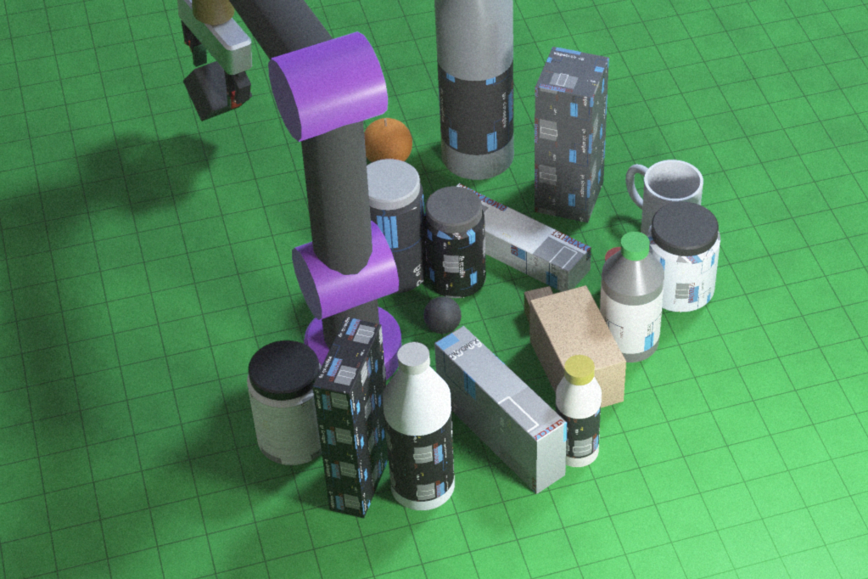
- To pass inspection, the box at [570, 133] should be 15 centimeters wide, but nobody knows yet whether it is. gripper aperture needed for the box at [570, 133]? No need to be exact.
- Around 8 centimeters
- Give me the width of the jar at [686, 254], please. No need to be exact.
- Around 7 centimeters
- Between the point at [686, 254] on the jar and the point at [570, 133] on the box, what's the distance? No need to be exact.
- Around 20 centimeters
